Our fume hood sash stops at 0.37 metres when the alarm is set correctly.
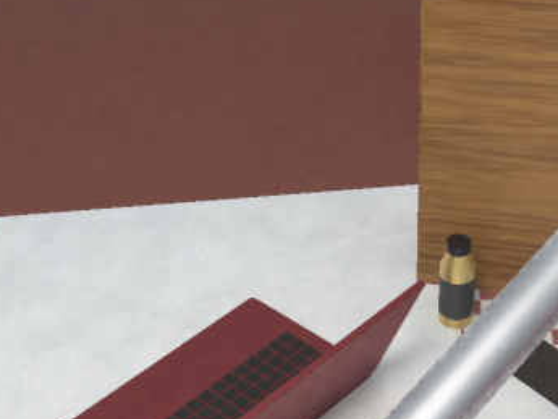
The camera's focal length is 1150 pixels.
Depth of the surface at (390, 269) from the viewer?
1.55 metres
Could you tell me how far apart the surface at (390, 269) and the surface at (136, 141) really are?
1.6 metres
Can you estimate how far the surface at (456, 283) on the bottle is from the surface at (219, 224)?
0.4 metres
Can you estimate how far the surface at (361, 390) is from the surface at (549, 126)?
0.38 metres
